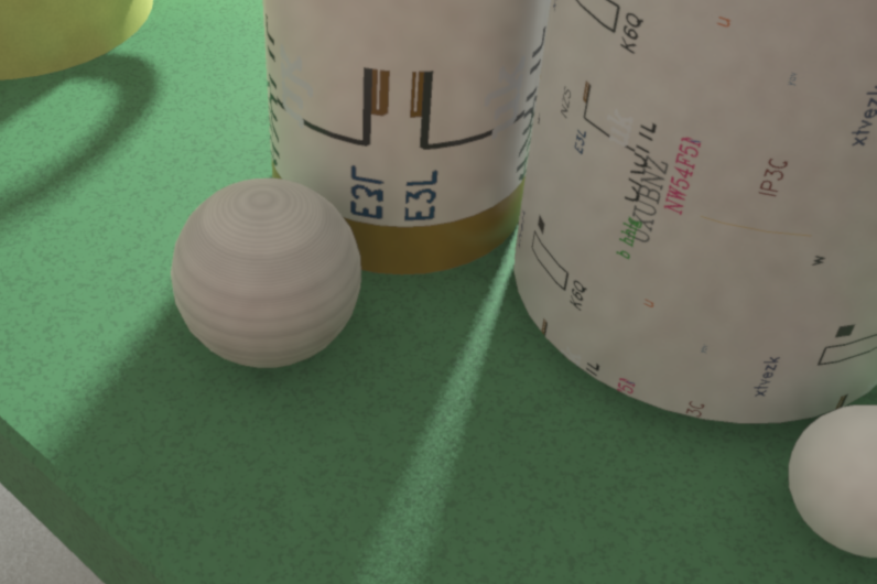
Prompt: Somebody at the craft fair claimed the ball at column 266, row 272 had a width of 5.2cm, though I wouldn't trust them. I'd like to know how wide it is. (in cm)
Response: about 3.8 centimetres

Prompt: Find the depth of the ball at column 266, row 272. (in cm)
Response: about 20.8 centimetres

